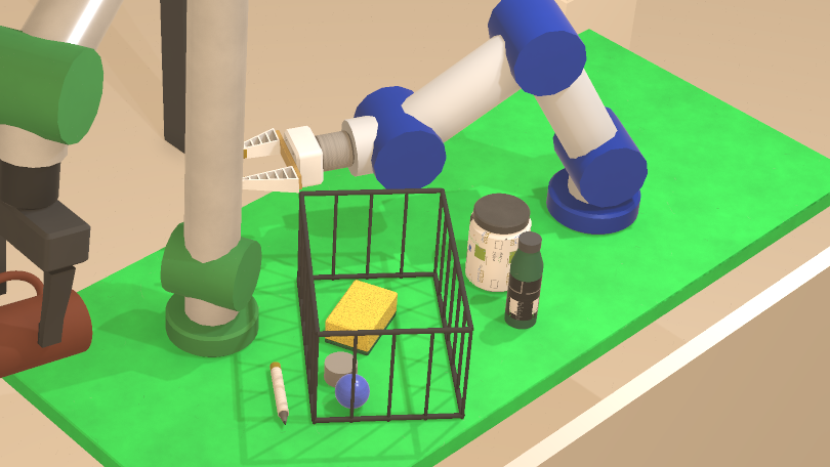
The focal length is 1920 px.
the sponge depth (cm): 250
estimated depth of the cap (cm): 244
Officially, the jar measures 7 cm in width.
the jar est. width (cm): 7
